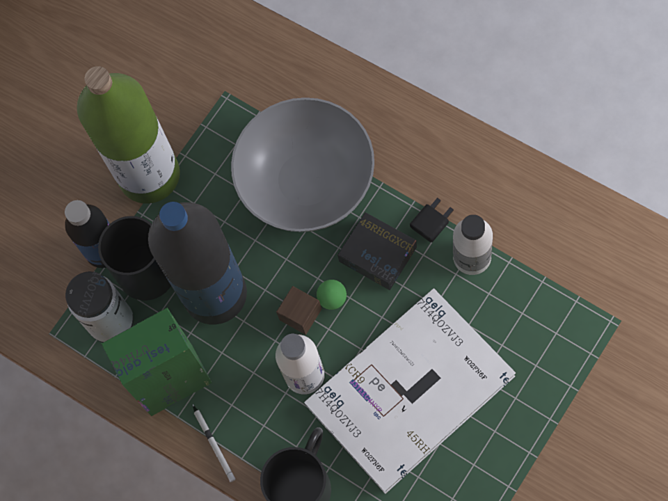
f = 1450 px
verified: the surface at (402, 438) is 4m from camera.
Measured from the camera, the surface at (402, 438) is 4m away.
